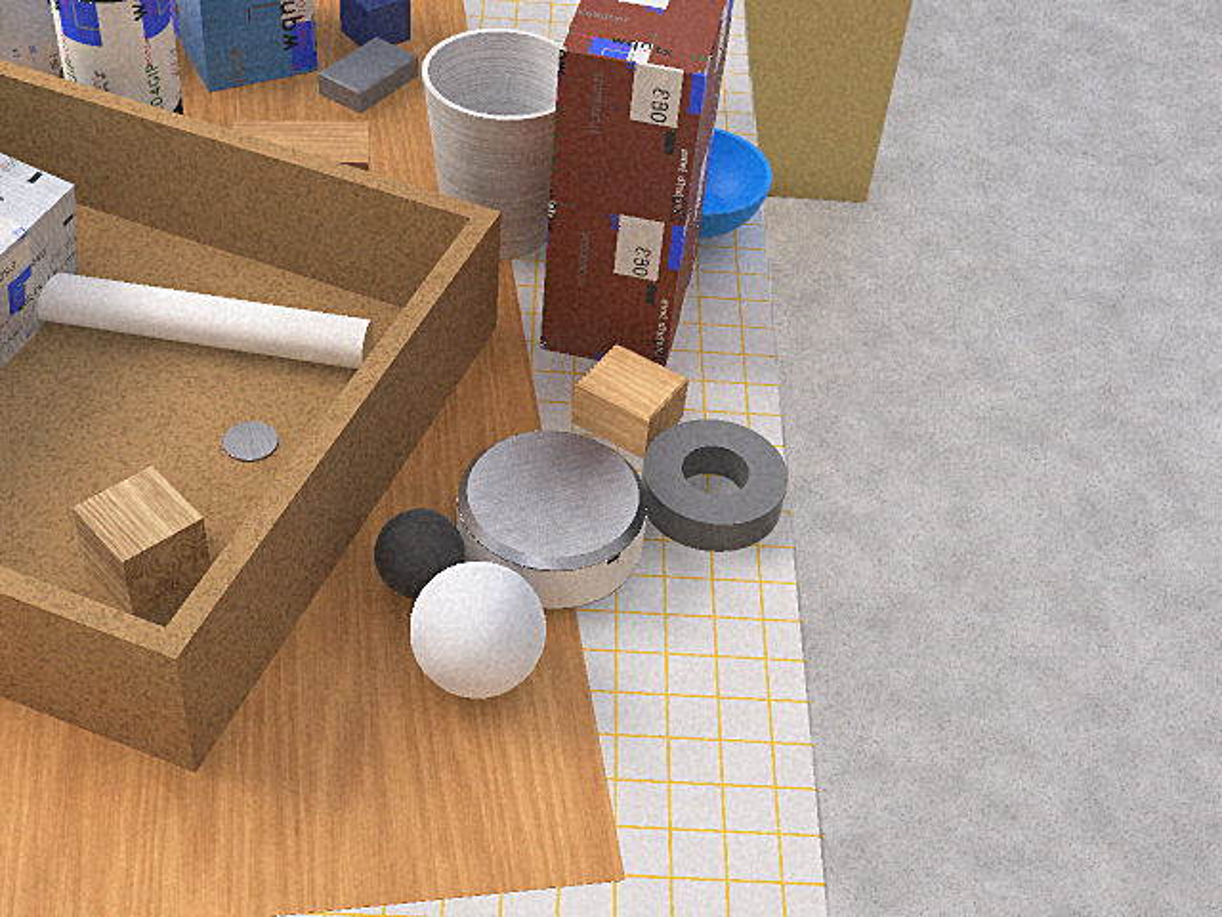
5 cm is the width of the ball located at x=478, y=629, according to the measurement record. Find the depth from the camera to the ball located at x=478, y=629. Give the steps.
Physical size ≈ 5.0 cm (given)
Opposite edges: (411, 630), (545, 630)
Size in the image = 545 − 411 = 134 px
Focal length ≈ 1690 px
Distance from the camera = focal length × physical size ÷ size in the image = 1690 × 5.0 ÷ 134 = 63.1 cm
